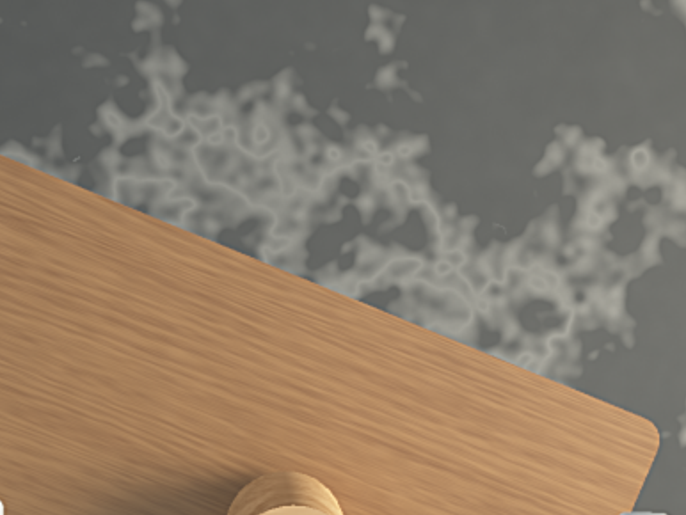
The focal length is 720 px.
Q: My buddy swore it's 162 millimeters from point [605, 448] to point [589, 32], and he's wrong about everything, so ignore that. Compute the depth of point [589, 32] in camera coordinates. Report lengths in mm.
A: 251 mm
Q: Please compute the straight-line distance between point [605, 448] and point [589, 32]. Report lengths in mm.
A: 139 mm
